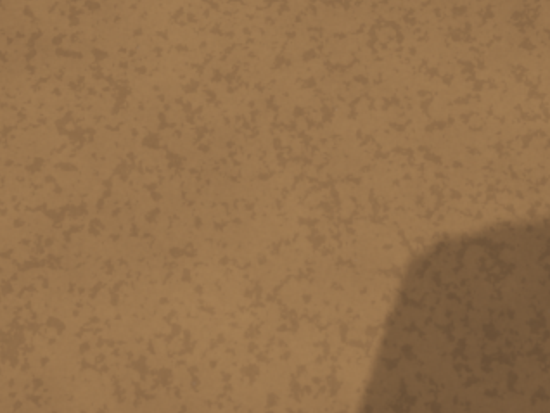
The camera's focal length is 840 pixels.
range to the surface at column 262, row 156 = 16.7 centimetres.
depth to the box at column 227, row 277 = 16.1 centimetres.
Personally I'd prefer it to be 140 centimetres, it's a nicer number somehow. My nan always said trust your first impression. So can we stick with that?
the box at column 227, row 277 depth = 16.1 centimetres.
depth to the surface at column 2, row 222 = 16.7 centimetres.
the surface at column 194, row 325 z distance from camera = 15.9 centimetres.
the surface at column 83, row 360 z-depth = 15.9 centimetres.
